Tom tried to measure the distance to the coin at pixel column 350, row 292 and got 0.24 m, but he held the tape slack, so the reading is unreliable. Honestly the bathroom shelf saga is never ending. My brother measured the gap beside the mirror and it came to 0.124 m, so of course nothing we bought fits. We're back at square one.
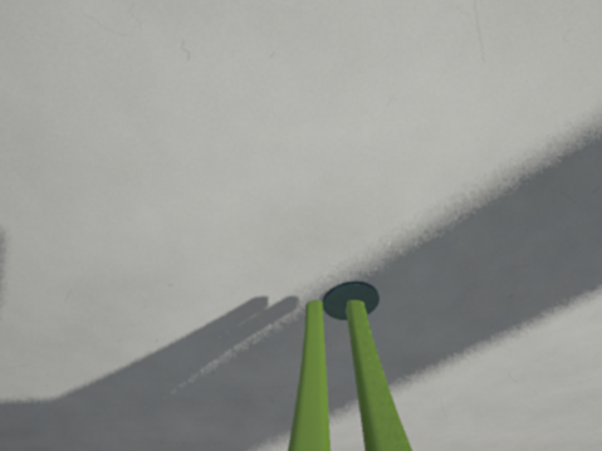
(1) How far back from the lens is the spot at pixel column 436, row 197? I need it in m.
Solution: 0.122 m
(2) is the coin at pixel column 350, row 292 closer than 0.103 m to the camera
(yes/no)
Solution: no
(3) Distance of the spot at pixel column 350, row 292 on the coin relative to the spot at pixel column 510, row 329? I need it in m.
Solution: 0.098 m
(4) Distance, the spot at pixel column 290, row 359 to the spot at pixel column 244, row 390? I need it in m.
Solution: 0.041 m
